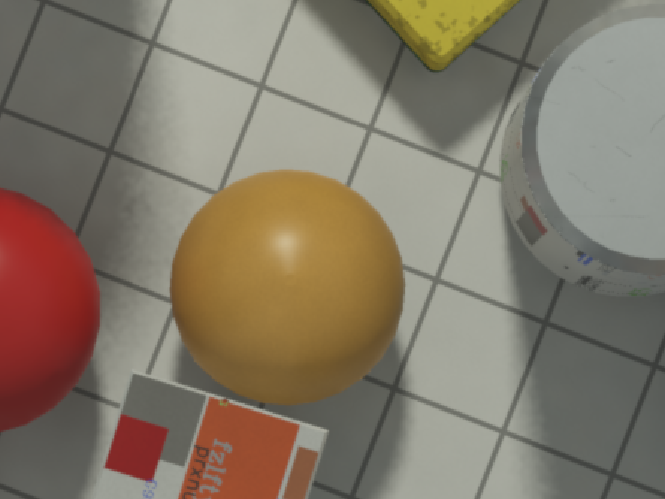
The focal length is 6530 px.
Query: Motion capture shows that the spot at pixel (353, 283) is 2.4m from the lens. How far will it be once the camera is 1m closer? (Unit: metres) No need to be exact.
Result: 1.4m
